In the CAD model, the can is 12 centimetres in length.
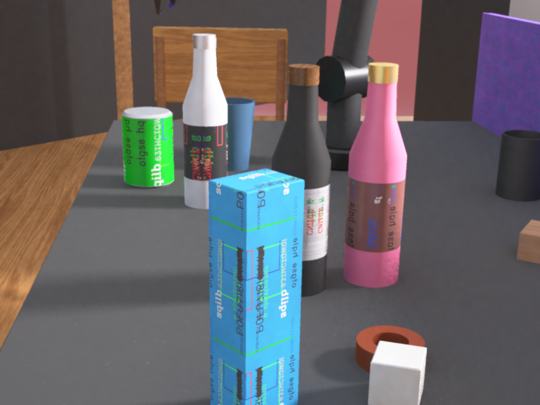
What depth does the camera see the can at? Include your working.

Actual size = 12.0 cm (your figure)
Edges: (146, 107), (149, 188)
Apparent size = sqrt((149 - 146)**2 + (188 - 107)**2) = 81 px
Focal length ~ 790 px
Depth = focal length * actual size / apparent size = 790 * 12.0 / 81 = 117.0 cm
